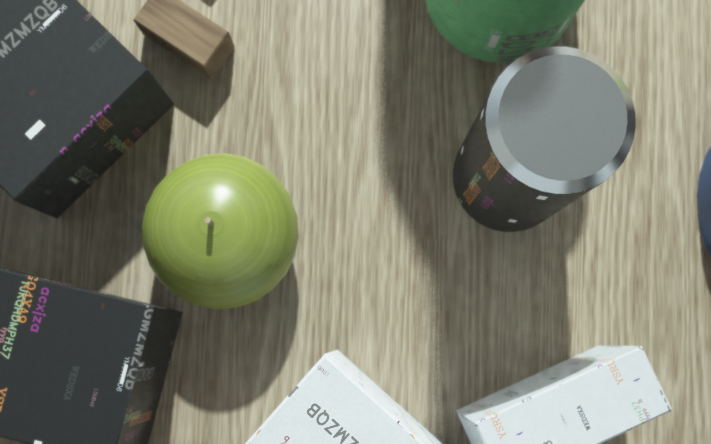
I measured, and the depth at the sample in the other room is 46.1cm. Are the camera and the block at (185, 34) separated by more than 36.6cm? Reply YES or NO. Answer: YES.
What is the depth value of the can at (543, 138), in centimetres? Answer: 36.1cm.
